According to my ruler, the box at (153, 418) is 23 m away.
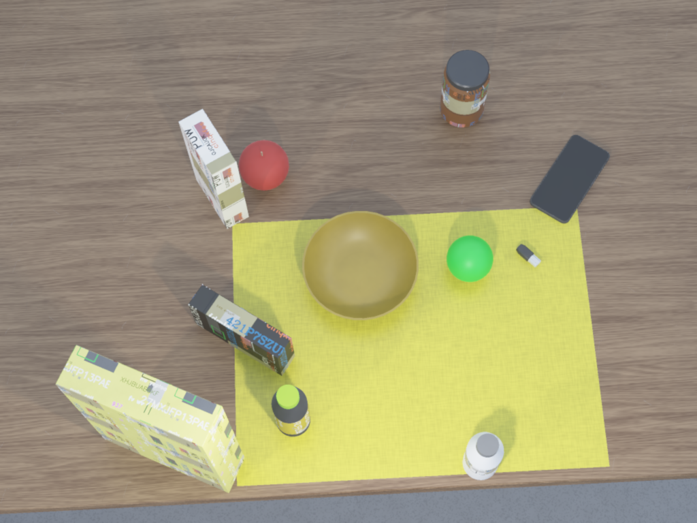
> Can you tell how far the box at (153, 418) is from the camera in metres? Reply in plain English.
I think there's been a mix-up: it looks like 1.48 m, not 23 m.
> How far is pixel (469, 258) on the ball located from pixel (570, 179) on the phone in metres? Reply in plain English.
Somewhere around 0.23 m.
